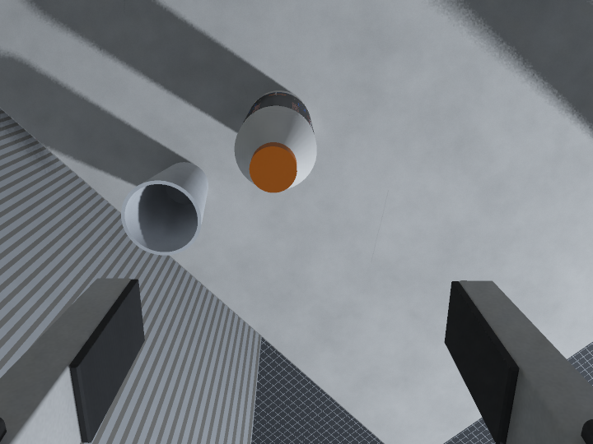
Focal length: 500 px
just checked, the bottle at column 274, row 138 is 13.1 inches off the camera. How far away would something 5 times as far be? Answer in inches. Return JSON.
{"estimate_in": 65.5}

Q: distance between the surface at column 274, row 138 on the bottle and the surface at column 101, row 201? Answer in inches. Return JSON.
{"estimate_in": 37.6}

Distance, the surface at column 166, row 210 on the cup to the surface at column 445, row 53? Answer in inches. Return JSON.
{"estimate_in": 11.9}

